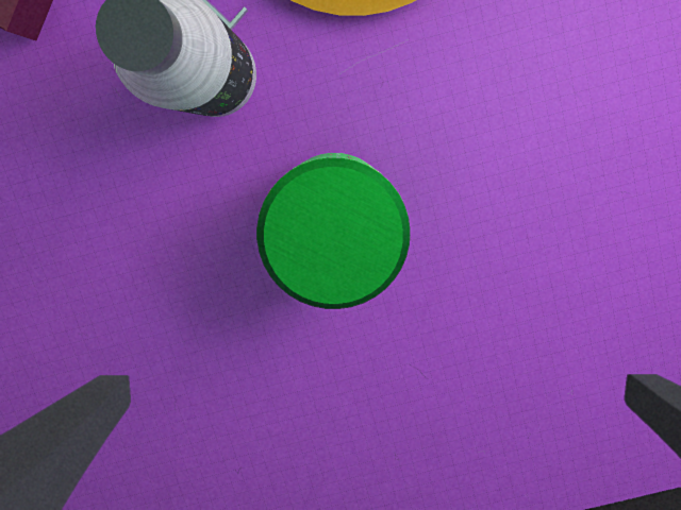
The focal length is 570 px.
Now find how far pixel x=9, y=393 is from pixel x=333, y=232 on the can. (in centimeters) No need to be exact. Approx. 29 cm.
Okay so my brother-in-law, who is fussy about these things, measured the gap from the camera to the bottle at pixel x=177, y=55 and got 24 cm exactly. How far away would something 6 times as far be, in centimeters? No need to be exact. 144 cm.
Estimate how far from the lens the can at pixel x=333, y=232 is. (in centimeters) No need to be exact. Approx. 28 cm.
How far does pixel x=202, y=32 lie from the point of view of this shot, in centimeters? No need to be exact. Approx. 26 cm.
